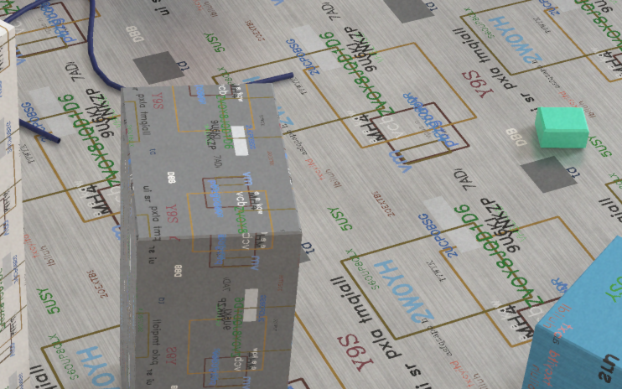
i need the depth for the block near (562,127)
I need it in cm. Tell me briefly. 100.6 centimetres from the camera.
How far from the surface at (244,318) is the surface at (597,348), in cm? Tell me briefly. About 17.2 centimetres apart.
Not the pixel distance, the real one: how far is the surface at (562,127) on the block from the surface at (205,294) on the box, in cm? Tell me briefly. Roughly 33.7 centimetres in a straight line.
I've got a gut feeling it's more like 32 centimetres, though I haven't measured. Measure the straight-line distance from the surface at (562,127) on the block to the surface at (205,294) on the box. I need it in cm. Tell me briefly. Estimated: 33.7 centimetres.
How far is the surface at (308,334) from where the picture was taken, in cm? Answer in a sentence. I'd say 89.8 centimetres.
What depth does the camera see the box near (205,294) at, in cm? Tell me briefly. About 72.6 centimetres.
